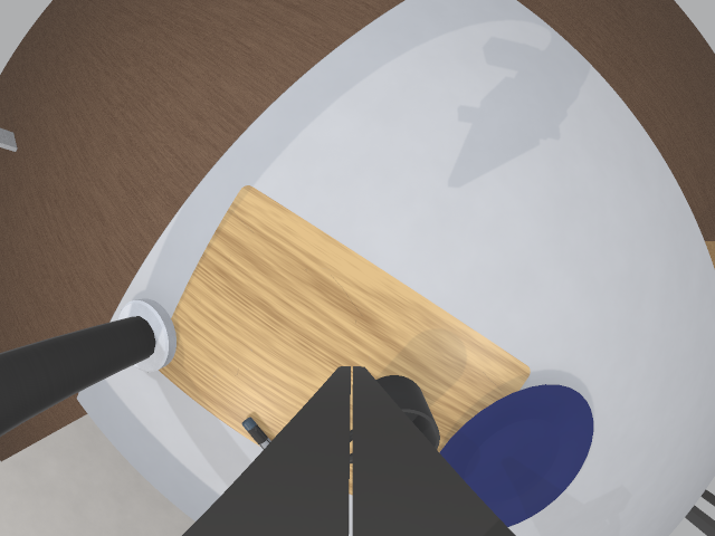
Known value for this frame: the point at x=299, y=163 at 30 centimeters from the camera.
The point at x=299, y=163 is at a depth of 30 centimeters.
